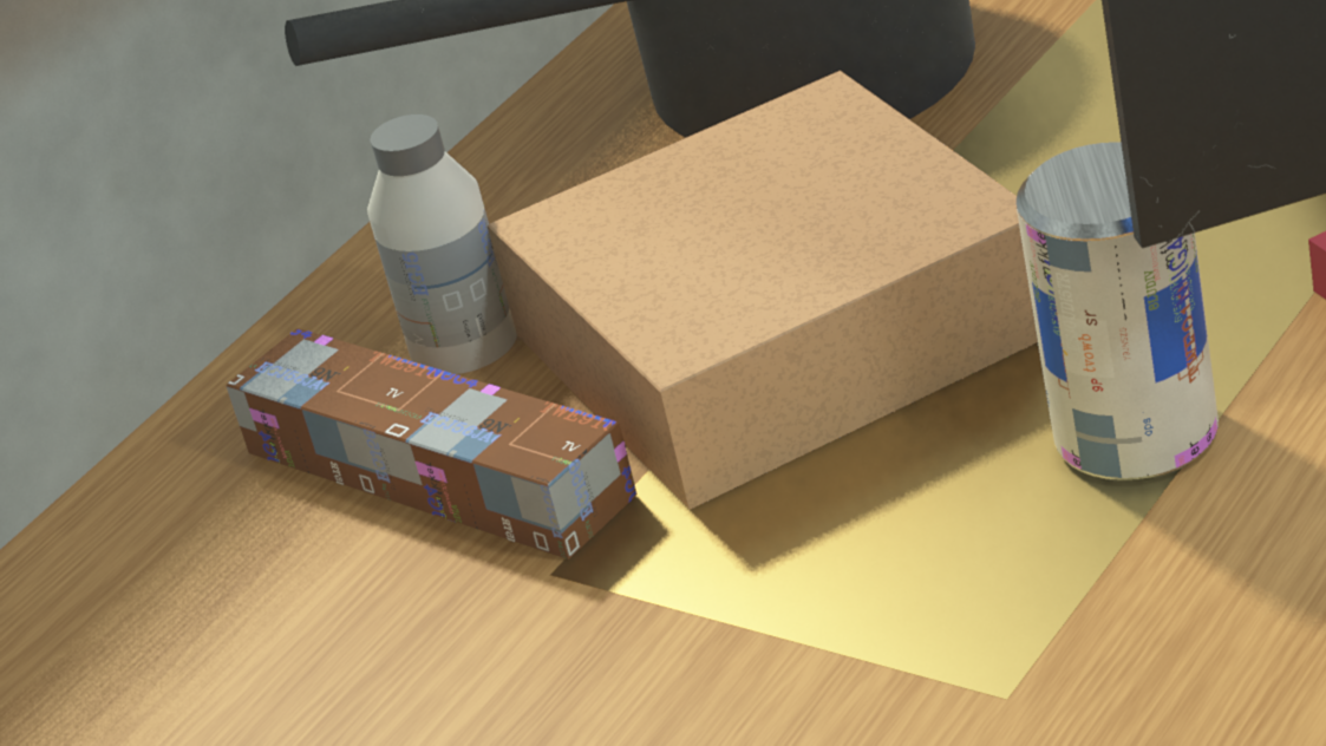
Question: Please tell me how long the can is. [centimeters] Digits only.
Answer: 13.4

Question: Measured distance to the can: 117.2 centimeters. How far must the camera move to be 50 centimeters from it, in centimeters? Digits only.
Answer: 67.2

